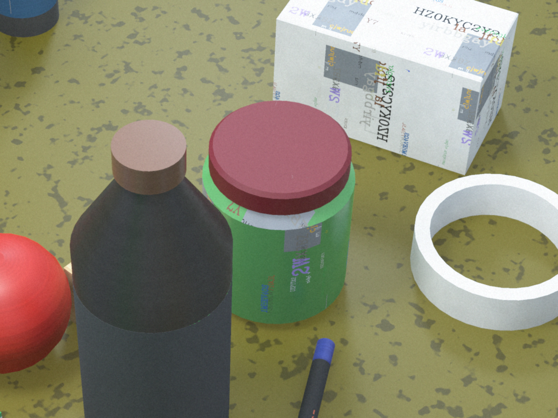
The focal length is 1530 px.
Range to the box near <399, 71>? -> 839 millimeters.
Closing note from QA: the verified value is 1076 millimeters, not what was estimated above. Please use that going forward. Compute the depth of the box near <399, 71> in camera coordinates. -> 1076 millimeters.
